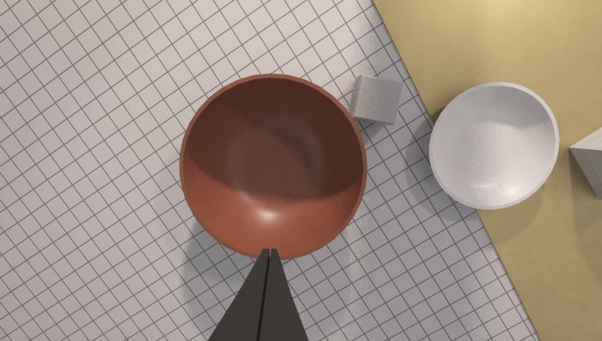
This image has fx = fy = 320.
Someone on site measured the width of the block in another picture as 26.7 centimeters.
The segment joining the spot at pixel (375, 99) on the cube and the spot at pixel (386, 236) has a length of 12.8 centimeters.
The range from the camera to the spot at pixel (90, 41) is 28.2 centimeters.
